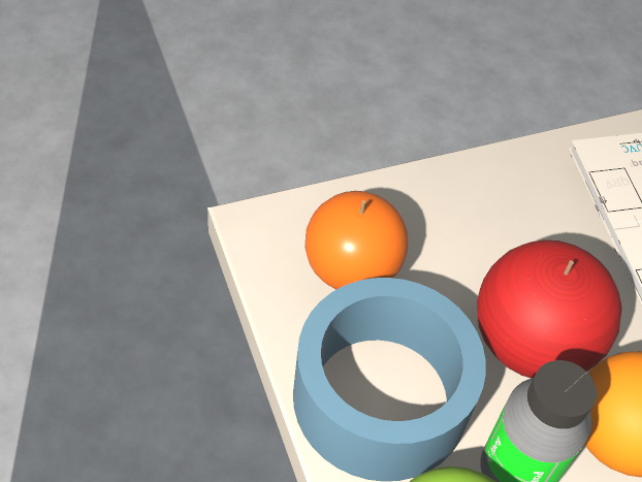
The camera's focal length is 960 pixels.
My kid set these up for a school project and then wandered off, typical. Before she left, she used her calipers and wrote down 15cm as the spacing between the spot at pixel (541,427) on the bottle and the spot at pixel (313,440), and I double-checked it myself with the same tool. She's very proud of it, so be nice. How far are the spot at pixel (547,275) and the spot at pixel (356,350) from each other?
Approximately 14cm.
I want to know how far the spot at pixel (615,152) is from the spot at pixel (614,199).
Approximately 5cm.
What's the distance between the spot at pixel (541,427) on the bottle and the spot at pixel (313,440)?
15cm.
